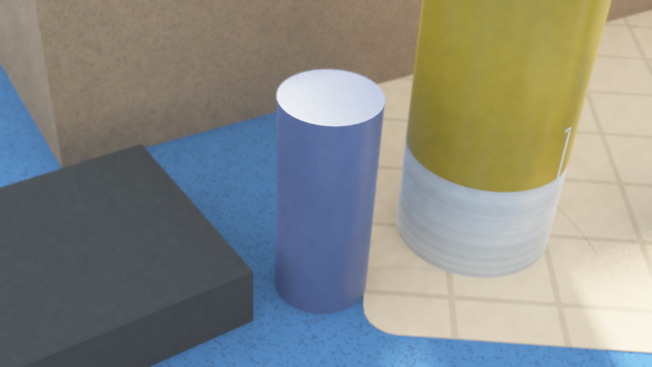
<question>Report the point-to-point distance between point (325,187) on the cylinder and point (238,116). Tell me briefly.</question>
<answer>Point (325,187) on the cylinder and point (238,116) are 13.6 centimeters apart.</answer>
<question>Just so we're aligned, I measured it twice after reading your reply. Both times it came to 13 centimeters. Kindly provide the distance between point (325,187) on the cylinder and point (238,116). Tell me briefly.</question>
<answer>A string stretched from point (325,187) on the cylinder to point (238,116) would measure 13 centimeters.</answer>
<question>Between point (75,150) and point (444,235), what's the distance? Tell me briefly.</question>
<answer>Point (75,150) and point (444,235) are 15 centimeters apart.</answer>
